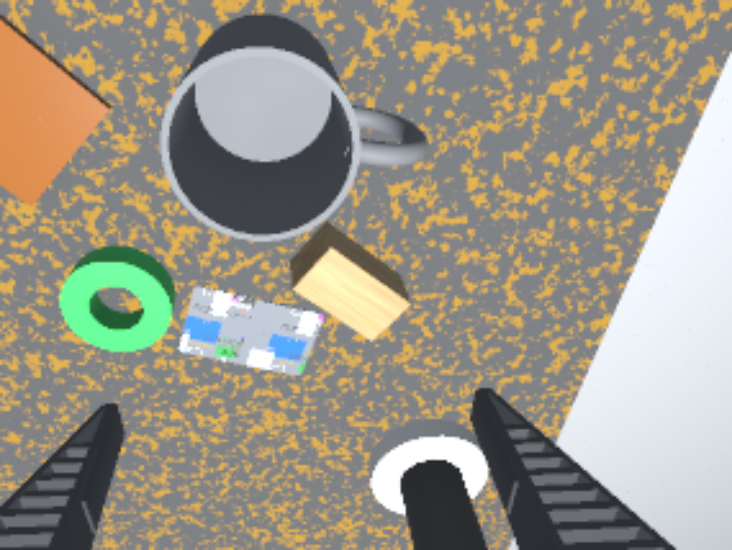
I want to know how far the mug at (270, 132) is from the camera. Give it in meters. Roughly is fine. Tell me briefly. The mug at (270, 132) sits 0.3 m from the camera.
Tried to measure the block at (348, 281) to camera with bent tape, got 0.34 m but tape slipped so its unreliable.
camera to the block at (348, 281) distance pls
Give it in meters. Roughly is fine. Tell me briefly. The block at (348, 281) is at a depth of 0.32 m.
